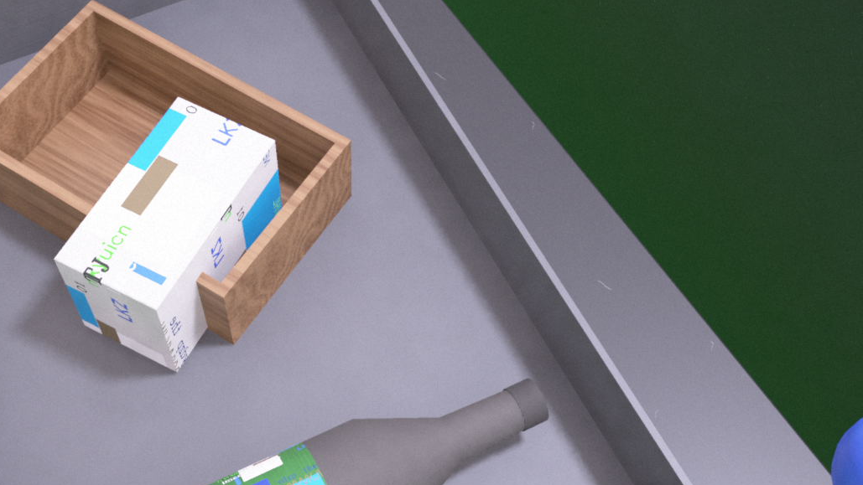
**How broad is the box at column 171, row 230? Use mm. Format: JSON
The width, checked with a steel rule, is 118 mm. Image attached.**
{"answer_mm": 118}

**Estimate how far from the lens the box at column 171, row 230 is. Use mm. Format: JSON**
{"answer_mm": 872}

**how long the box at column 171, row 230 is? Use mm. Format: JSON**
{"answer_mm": 200}

